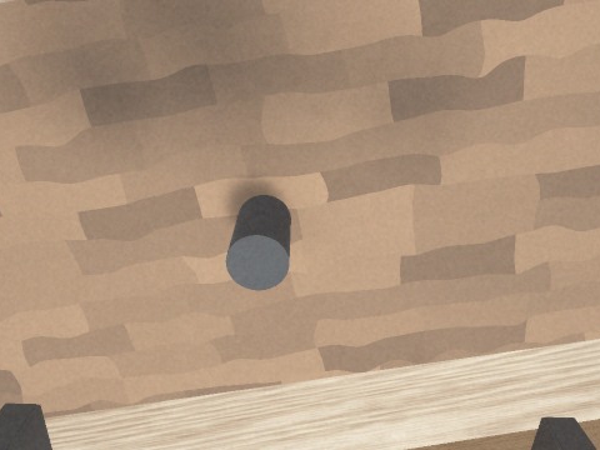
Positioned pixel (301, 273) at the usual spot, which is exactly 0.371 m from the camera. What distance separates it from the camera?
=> 0.371 m.
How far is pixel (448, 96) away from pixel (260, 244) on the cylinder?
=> 0.154 m.
